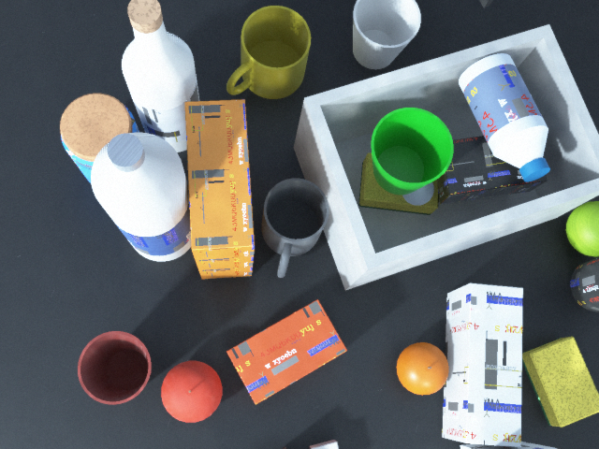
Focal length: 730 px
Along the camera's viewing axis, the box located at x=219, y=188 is 29.1 inches out.
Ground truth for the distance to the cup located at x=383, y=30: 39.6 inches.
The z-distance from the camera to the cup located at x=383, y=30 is 39.6 inches.
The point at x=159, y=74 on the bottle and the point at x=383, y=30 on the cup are 15.1 inches apart.
